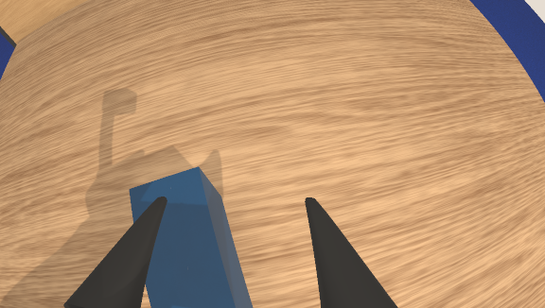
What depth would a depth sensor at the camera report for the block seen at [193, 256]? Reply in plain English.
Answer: I'd estimate 14.8 centimeters.
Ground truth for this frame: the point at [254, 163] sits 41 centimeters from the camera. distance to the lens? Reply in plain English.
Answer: It's 41 centimeters.
